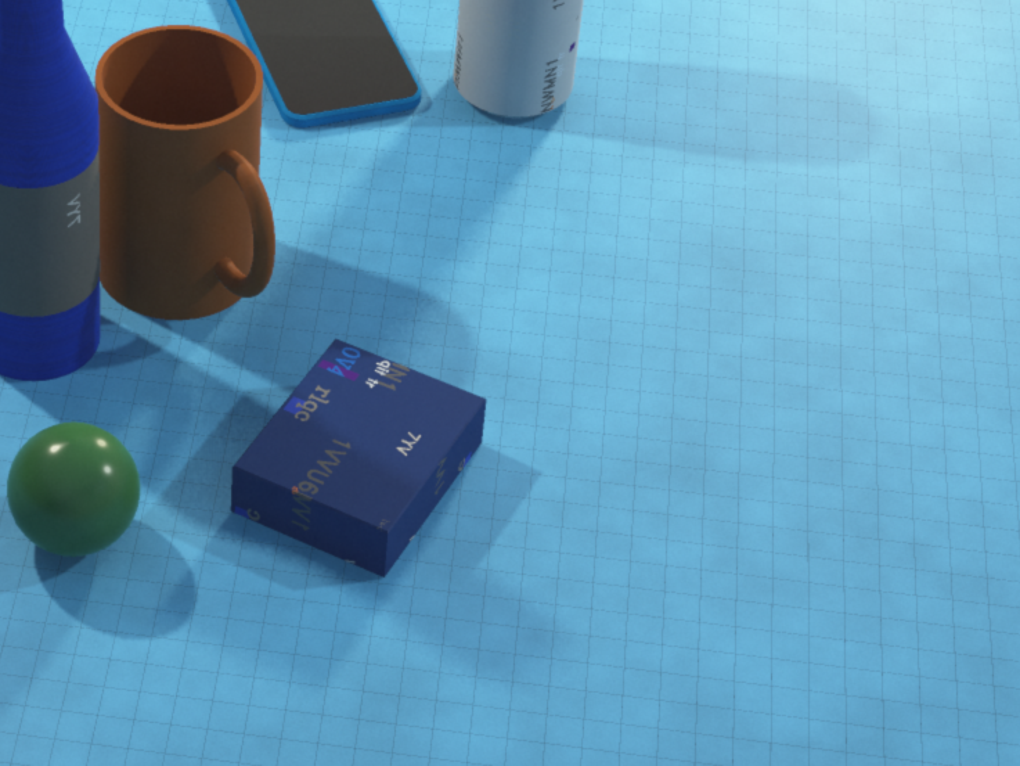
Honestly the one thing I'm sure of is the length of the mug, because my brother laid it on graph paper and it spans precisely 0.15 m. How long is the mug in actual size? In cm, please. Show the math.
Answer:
Real size ~ 15.0 cm (your figure)
There's nothing to calculate: the length is 15.0 cm.
